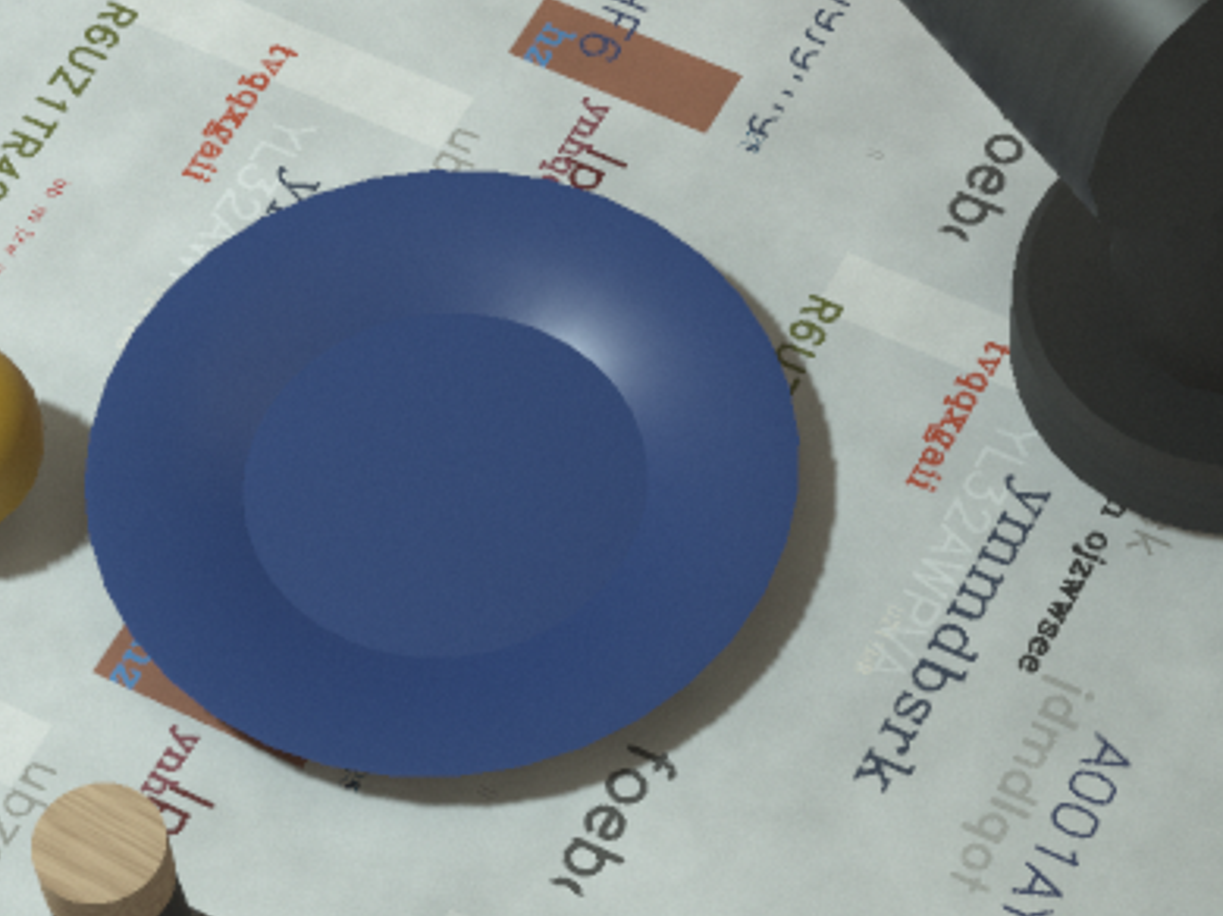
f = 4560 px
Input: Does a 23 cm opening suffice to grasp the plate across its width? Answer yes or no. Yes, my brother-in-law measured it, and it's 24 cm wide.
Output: no
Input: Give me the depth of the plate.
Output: about 155 cm
